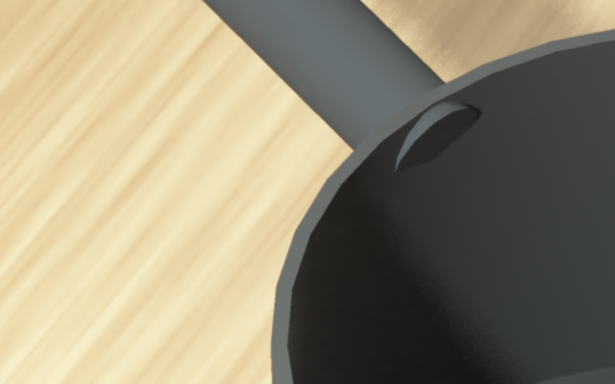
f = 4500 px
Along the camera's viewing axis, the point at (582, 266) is 36 inches out.
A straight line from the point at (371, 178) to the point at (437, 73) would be 6 inches long.
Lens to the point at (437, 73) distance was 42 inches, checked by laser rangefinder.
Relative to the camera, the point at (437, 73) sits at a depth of 42 inches.
